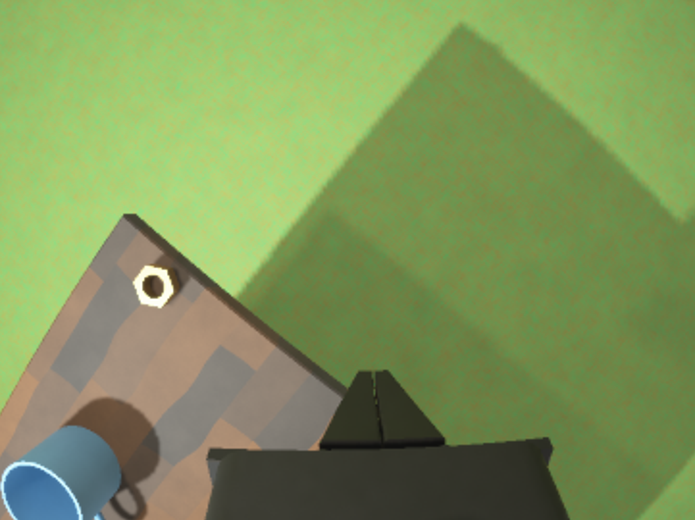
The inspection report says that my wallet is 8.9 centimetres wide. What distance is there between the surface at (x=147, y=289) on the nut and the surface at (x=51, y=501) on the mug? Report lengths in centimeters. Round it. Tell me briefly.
Close to 24 centimetres.
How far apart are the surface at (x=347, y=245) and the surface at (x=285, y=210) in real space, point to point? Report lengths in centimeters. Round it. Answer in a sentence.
That's roughly 18 centimetres.
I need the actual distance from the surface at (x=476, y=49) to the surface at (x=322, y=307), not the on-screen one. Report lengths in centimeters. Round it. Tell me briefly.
Around 80 centimetres.
